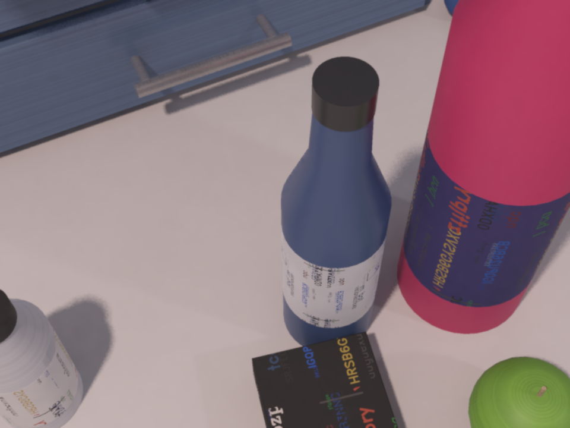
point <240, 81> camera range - 26.2 inches
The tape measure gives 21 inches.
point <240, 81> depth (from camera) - 21 inches
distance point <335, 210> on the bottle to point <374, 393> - 4.5 inches
